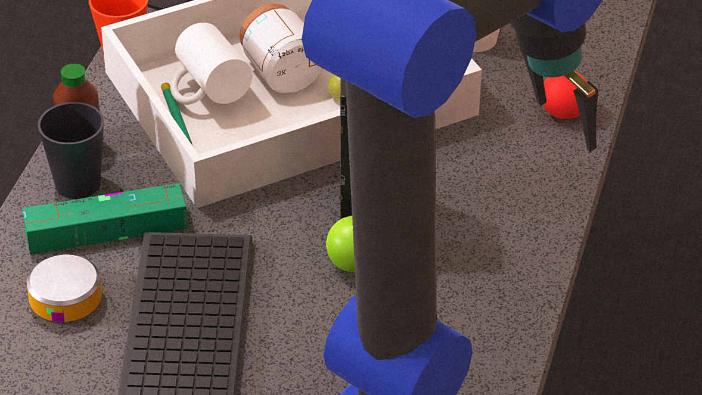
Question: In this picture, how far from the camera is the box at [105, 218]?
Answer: It's 2.39 metres away.

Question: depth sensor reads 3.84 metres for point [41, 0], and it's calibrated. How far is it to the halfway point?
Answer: It works out to 1.92 metres.

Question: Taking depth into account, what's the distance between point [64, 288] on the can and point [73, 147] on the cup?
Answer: Straight line: 0.19 metres.

